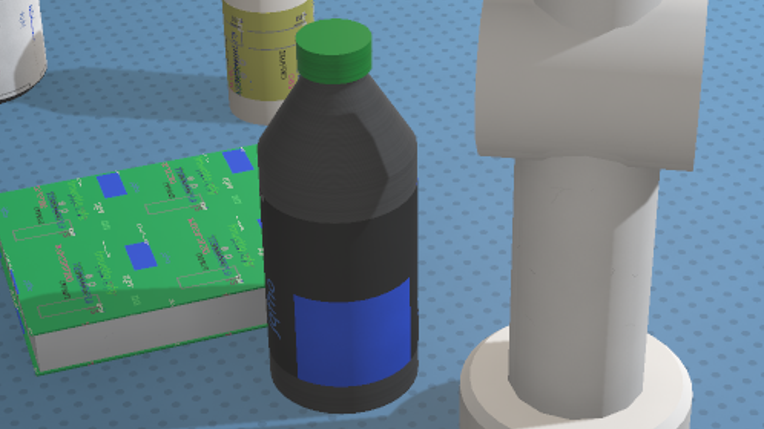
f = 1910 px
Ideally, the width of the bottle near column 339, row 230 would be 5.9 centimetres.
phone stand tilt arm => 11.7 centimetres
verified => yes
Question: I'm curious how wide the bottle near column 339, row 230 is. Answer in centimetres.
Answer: 6.3 centimetres

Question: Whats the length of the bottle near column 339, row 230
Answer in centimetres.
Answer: 17.1 centimetres

